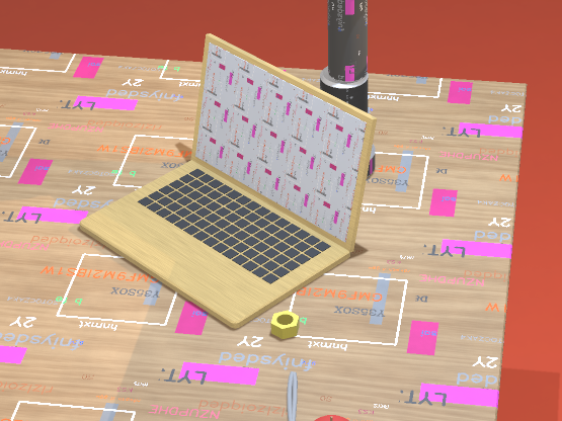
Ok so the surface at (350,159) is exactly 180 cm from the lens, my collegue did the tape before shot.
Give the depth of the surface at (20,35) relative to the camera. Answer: 363 cm
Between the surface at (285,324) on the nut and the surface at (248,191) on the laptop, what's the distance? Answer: 24 cm
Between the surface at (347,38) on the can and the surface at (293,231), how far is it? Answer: 23 cm
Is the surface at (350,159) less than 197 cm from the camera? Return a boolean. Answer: true
